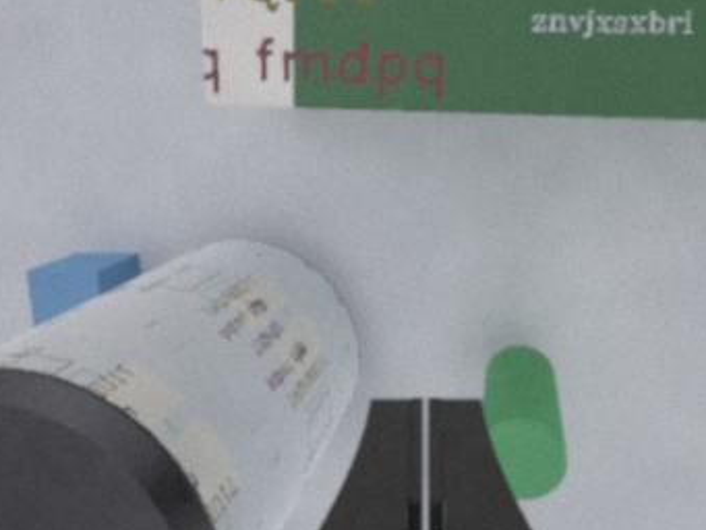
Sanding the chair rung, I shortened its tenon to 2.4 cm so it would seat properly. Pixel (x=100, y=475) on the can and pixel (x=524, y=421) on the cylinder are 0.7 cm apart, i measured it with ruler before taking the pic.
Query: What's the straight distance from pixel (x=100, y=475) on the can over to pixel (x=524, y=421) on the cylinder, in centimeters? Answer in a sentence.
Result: 0.7 cm can't be right. It looks like about 9.4 cm.
